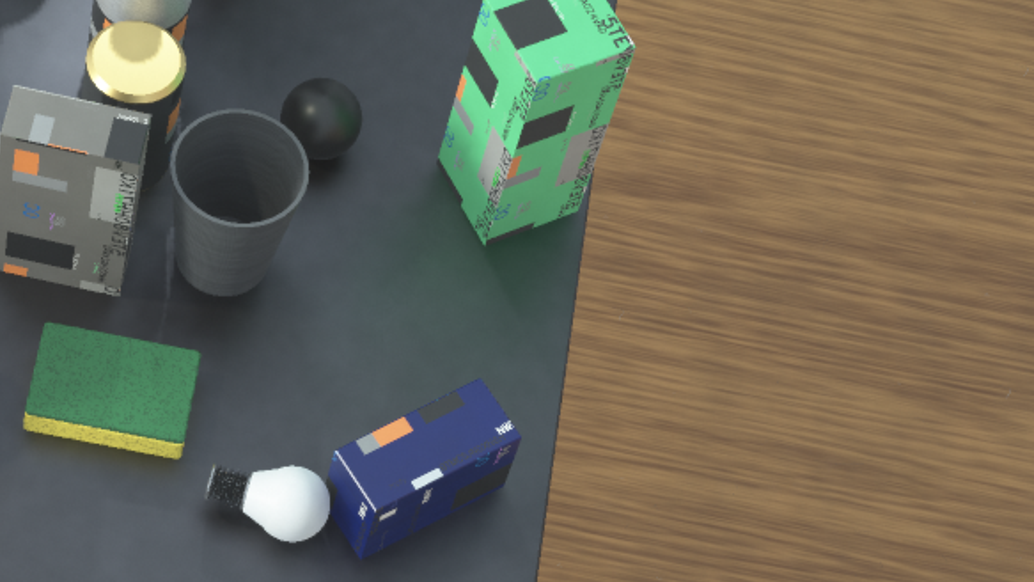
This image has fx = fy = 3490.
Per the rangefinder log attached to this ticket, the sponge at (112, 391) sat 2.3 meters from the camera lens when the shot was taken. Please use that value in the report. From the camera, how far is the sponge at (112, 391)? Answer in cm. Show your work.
Distance = 230.0 cm (from the question)
Answer: 230.0 cm
